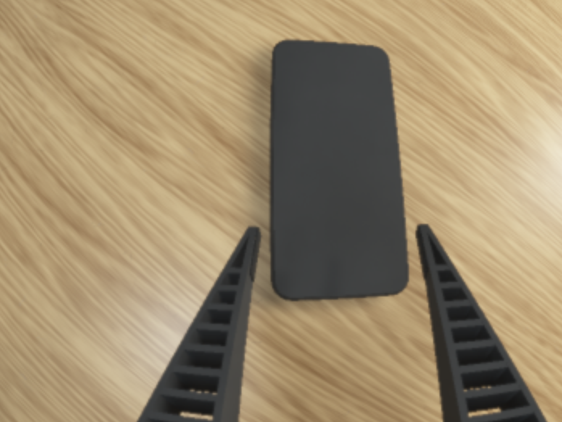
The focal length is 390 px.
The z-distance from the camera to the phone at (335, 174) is 20.4 centimeters.
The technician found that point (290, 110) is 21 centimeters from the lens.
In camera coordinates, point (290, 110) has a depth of 21 centimeters.
